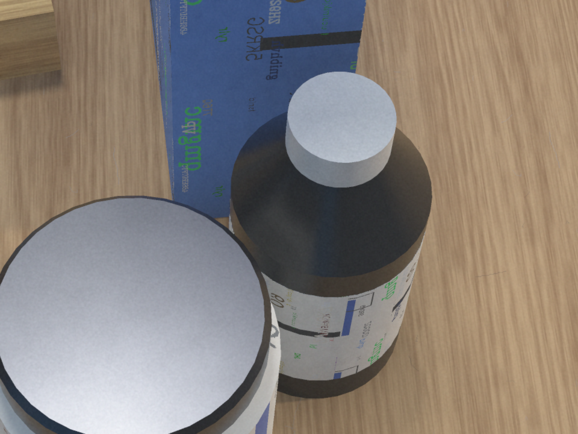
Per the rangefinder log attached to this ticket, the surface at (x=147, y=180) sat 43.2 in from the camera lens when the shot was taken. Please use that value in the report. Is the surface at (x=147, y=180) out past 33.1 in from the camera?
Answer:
yes
